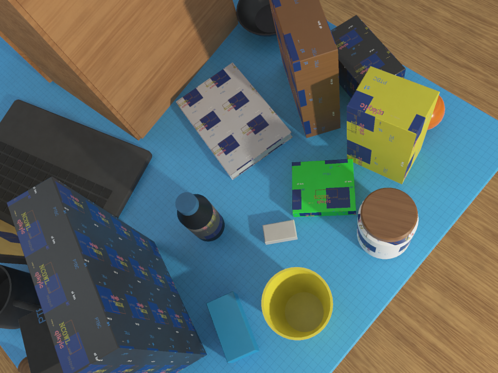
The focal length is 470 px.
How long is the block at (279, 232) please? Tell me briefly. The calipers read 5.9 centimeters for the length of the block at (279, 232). 5.9 centimeters end to end.
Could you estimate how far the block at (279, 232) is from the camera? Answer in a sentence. The camera is 85.7 centimeters from the block at (279, 232).
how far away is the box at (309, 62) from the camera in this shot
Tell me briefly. 70.9 centimeters from the camera.
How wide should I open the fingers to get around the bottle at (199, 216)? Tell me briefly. 5.8 centimeters
